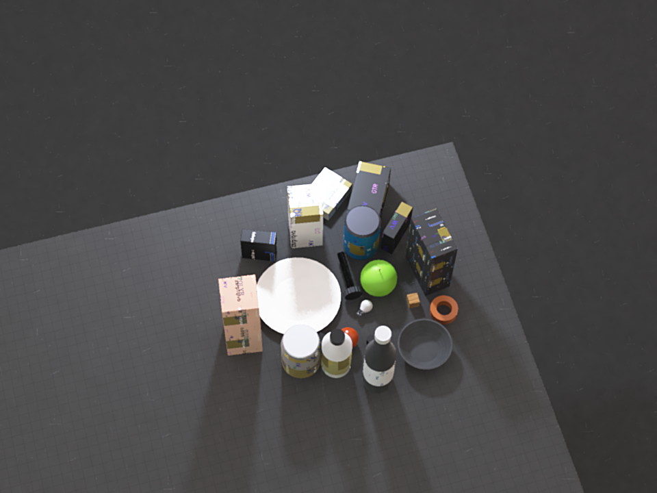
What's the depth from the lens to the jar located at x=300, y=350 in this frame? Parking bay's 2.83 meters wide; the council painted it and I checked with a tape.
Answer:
2.64 meters.
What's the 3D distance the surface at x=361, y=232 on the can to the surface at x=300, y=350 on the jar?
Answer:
0.28 meters.
